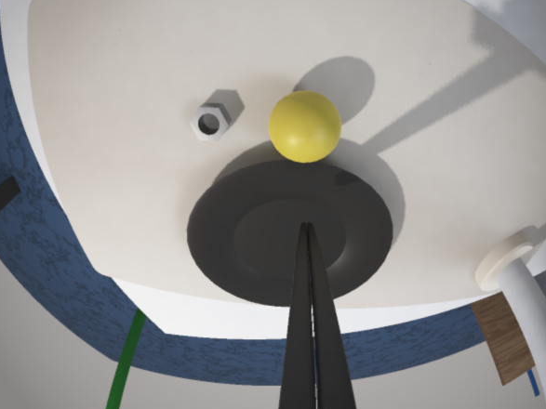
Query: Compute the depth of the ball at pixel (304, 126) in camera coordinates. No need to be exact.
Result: It's about 10cm away.
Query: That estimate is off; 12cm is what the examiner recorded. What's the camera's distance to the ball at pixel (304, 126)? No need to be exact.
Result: 12cm from the camera.
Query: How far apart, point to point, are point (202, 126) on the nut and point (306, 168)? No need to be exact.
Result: I get 8cm.
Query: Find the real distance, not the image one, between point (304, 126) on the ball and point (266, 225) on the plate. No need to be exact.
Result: Straight line: 11cm.
